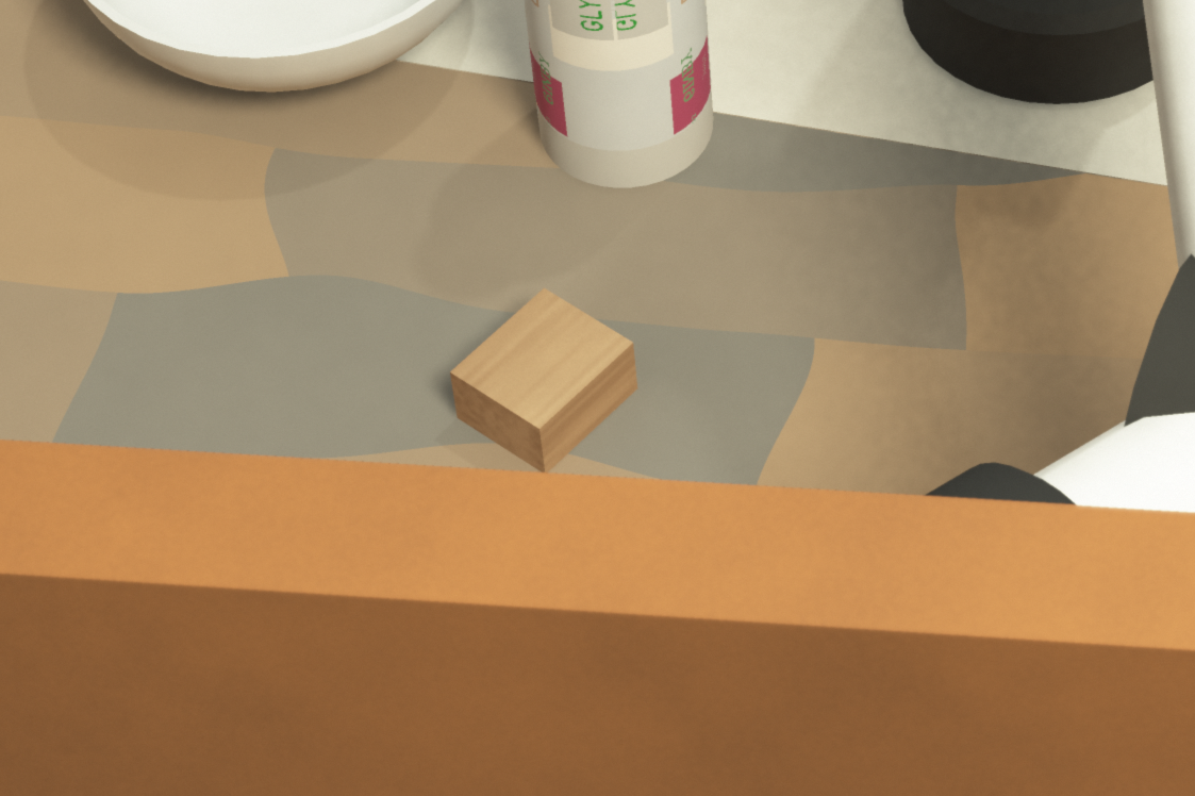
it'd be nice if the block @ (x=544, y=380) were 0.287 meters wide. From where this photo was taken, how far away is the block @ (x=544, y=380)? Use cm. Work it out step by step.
Real size ≈ 4.2 cm
Endpoints: (485, 434), (603, 325)
Size in the image = √((603 - 485)² + (434 - 325)²) = 161 px
Focal length ≈ 3720 px
Depth = focal length · real size / size in the image = 3720 · 4.2 / 161 = 97.0 cm
